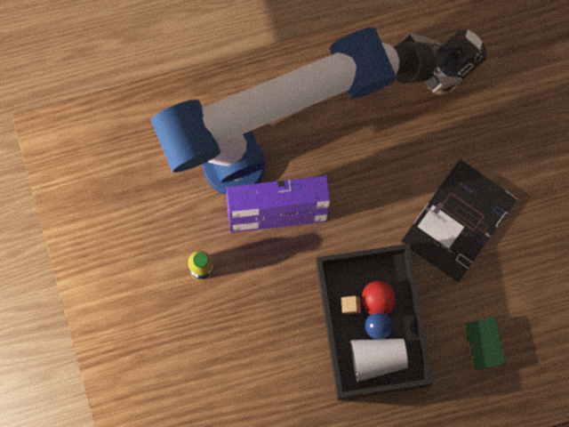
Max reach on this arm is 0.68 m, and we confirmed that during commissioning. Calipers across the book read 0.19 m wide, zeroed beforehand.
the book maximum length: 0.28 m
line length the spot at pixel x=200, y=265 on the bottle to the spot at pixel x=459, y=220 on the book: 0.74 m
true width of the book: 0.19 m
